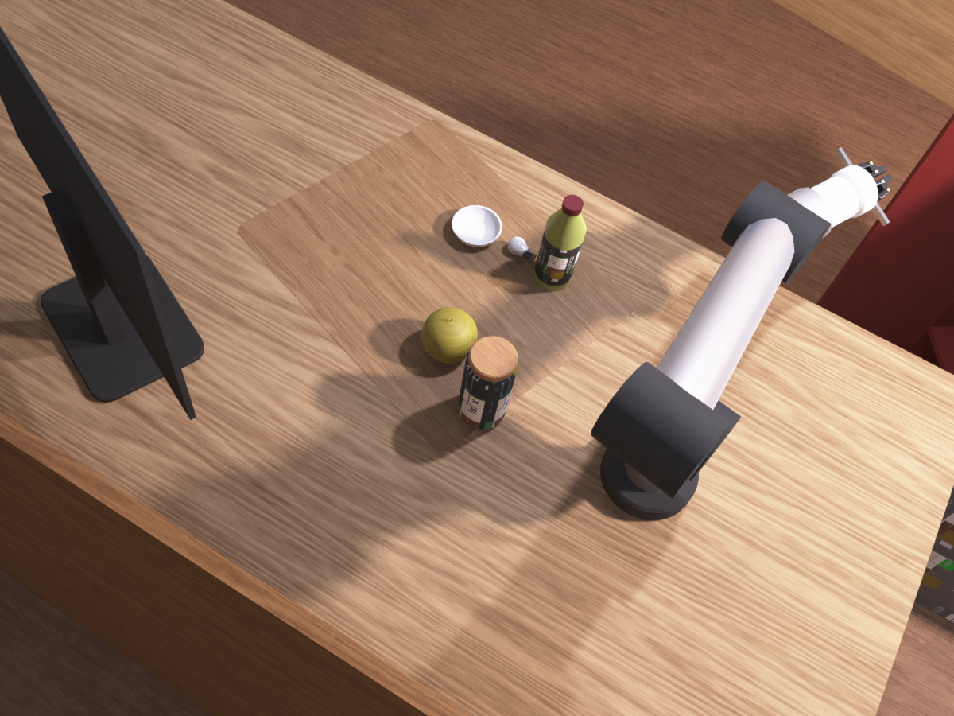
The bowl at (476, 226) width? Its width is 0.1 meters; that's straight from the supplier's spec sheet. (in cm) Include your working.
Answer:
Physical size = 10.0 cm (from the question)
No estimate is needed, so the answer is 10.0 cm.
